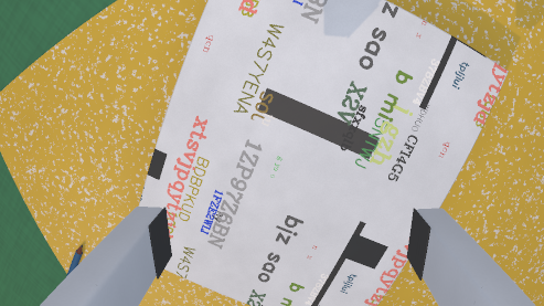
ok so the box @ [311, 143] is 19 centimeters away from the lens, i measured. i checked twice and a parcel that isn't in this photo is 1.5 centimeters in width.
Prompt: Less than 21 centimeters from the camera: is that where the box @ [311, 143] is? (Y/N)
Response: Y.

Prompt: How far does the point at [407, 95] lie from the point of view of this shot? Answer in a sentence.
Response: The distance from the camera to the point at [407, 95] is 18 centimeters.

